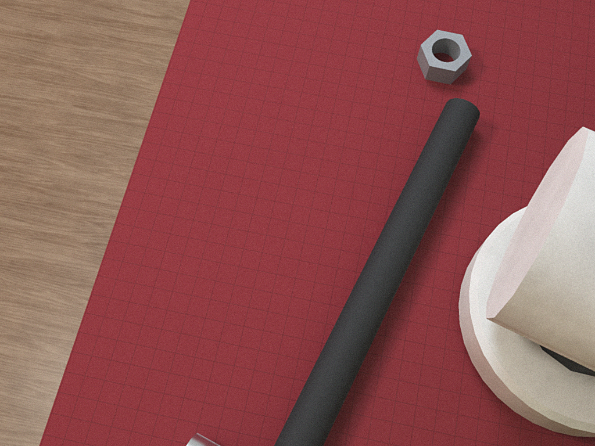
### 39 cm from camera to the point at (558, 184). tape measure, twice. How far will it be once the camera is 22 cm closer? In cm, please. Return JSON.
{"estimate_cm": 17}

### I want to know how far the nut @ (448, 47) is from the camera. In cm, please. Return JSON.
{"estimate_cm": 59.1}

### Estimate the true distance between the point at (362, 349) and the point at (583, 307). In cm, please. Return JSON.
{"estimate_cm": 16.8}

